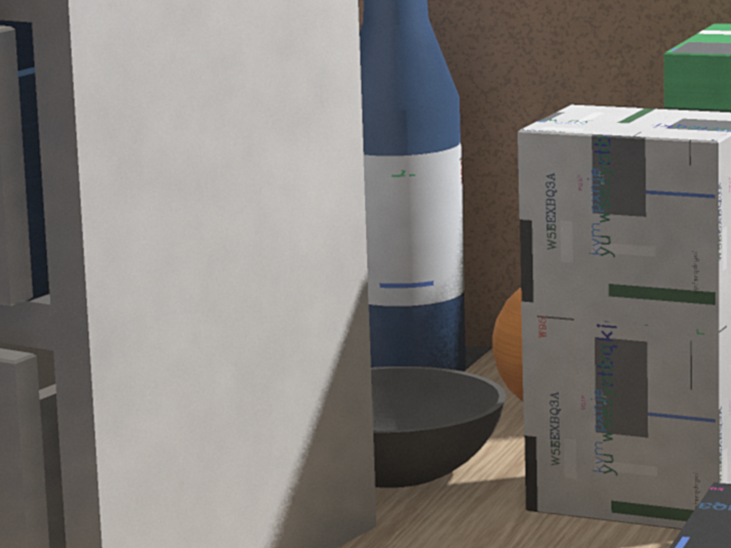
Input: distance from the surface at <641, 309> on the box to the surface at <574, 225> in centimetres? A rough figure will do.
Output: 4 centimetres
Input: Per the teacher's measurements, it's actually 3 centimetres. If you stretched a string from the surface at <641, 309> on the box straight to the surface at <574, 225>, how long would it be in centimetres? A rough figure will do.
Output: 3 centimetres
